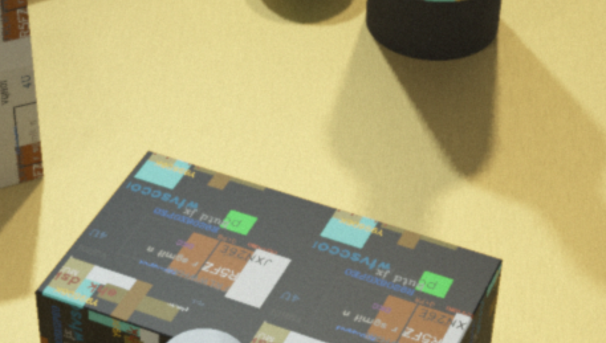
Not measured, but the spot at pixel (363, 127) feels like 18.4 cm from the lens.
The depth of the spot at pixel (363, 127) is 91.9 cm.
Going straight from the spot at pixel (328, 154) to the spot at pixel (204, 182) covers 13.8 cm.
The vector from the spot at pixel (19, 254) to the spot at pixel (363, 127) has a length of 19.9 cm.
